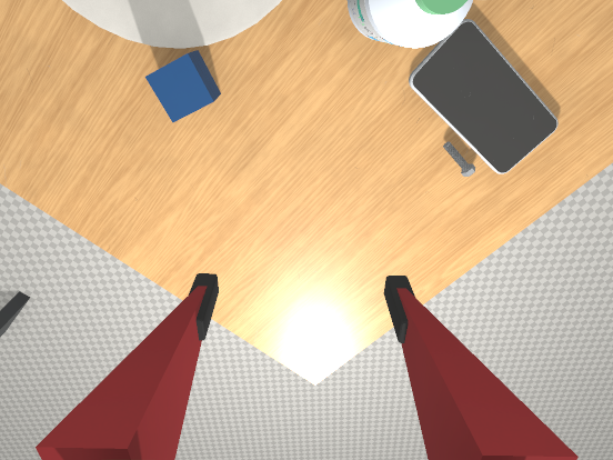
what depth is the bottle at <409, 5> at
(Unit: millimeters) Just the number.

239

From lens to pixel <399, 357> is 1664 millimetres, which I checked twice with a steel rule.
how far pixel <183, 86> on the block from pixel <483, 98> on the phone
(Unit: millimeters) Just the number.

278

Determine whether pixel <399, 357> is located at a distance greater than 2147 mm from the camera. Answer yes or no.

no

